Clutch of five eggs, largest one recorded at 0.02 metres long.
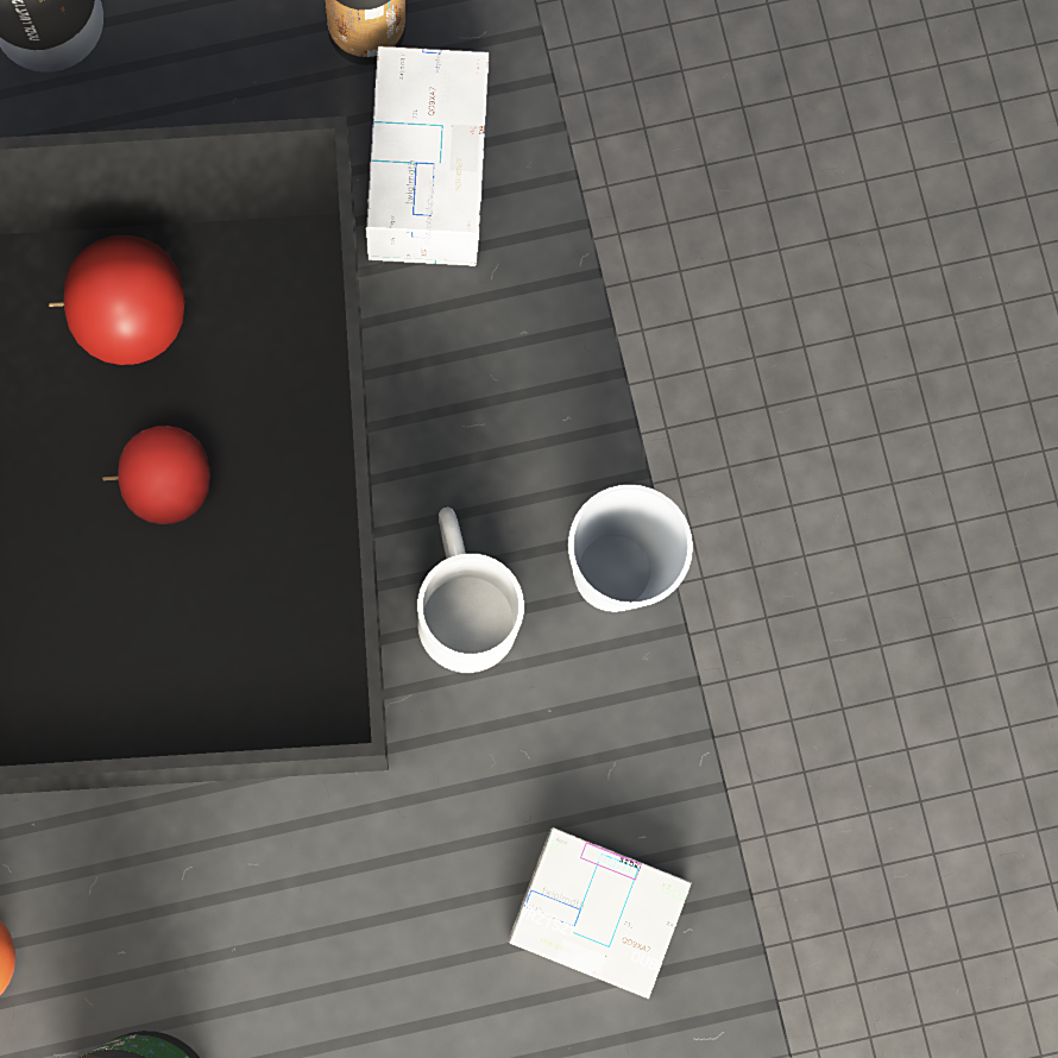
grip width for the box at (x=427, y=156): 0.07 metres
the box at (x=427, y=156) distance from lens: 1.4 metres
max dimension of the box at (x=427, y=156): 0.14 metres
